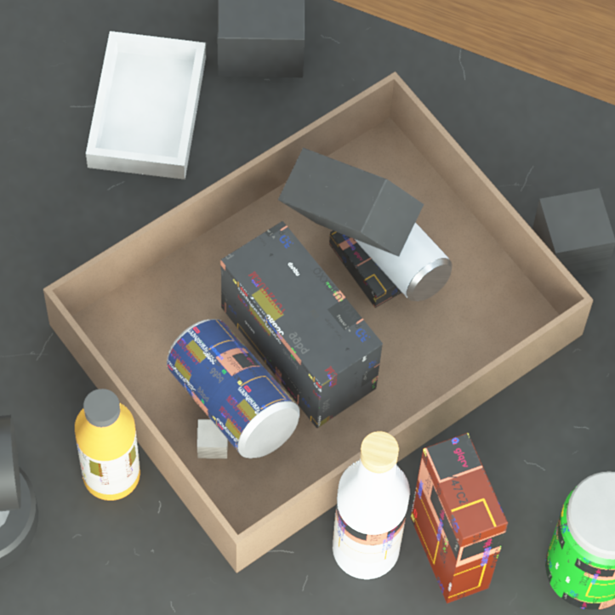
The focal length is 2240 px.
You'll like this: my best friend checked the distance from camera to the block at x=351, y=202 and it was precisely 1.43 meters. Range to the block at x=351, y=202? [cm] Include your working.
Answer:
Distance = 143.0 cm (your figure)
So the depth is 143.0 cm.
